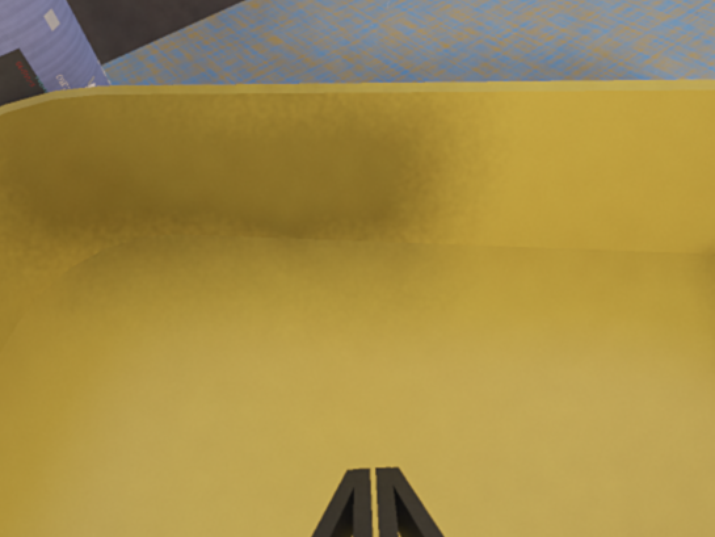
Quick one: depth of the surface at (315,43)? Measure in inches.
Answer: About 12.9 inches.
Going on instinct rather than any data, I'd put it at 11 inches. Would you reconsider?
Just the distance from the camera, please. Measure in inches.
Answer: About 12.9 inches.
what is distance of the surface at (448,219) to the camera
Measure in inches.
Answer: About 8.3 inches.
